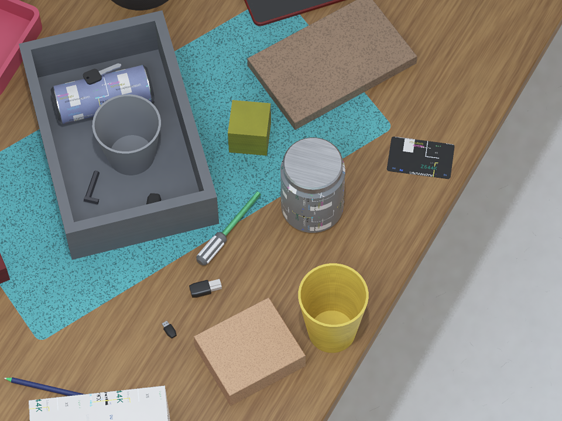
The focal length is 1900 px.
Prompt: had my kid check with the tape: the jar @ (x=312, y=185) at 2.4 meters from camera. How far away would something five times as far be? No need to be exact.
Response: 12 meters

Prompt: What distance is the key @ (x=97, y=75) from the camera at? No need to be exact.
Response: 2.6 meters

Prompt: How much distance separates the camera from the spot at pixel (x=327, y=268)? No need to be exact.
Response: 2.4 meters

